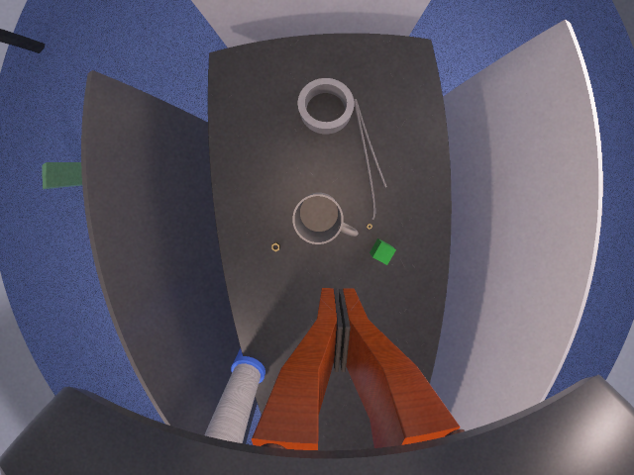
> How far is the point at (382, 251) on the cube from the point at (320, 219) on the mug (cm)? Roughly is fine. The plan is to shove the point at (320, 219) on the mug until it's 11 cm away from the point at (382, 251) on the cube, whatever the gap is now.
14 cm
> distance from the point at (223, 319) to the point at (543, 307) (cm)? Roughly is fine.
121 cm
